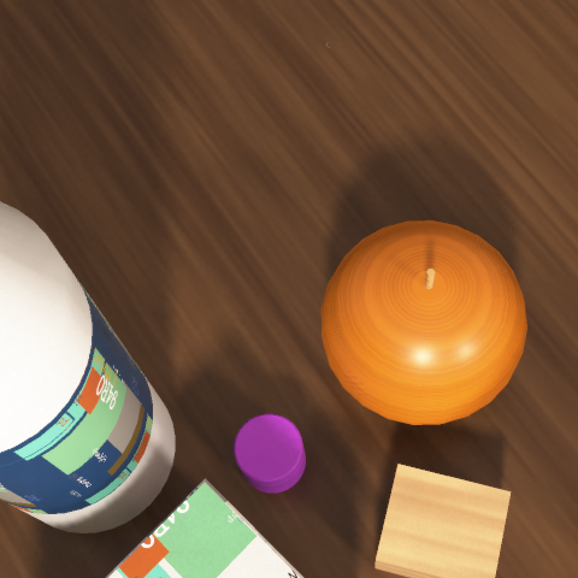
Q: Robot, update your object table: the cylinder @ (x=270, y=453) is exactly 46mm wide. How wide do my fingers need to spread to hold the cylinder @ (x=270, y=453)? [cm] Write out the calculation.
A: Real size = 4.6 cm (given)
There's nothing to calculate: the width is 4.6 cm.
